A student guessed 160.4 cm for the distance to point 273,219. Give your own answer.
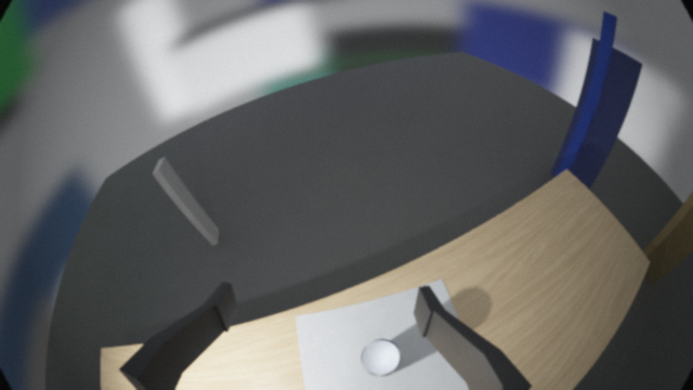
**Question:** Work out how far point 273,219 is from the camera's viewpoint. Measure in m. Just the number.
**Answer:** 1.907

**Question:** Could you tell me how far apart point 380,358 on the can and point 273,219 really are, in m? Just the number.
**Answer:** 1.719

